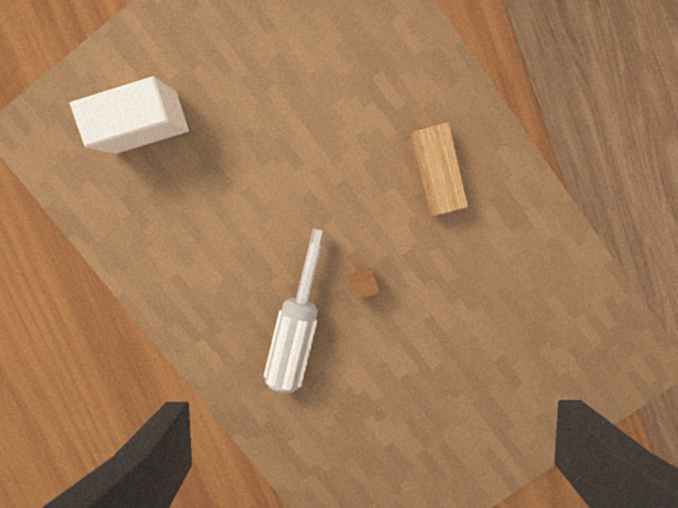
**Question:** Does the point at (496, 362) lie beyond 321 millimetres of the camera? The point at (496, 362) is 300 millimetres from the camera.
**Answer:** nope

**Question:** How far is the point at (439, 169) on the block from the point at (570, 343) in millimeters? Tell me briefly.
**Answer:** I get 146 millimetres.

